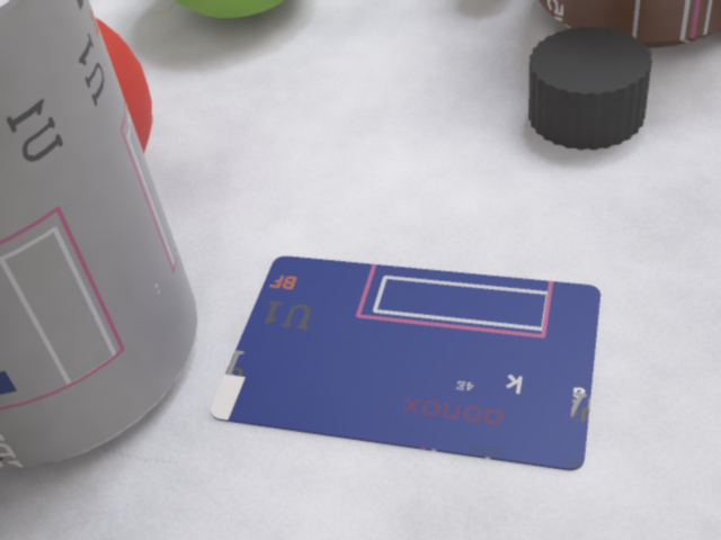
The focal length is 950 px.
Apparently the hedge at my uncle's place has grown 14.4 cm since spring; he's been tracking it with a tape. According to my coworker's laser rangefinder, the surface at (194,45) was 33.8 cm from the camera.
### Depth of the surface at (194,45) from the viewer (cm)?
33.8 cm

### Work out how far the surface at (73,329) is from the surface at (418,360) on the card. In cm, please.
approximately 8 cm

